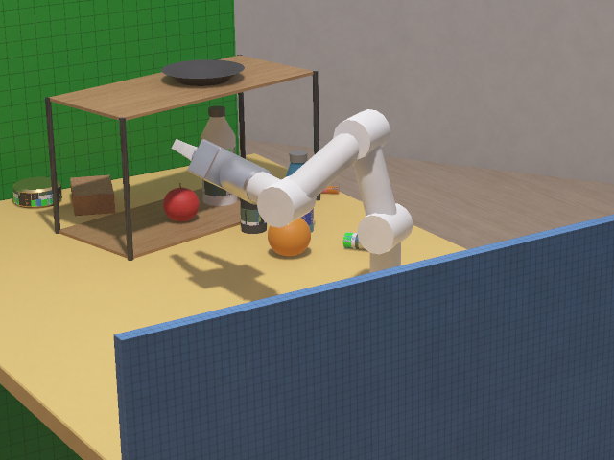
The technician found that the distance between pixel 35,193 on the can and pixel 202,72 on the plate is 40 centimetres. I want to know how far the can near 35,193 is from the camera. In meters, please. It's 3.05 metres away.
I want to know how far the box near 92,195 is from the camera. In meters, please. The camera is 3.01 metres from the box near 92,195.
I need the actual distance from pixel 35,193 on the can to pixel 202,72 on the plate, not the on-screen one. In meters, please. It's 0.4 metres.
